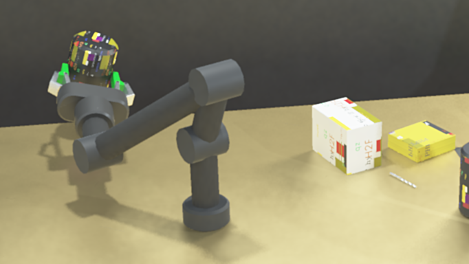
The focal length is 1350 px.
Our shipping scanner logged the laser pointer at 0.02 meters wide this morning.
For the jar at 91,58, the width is 0.08 meters.
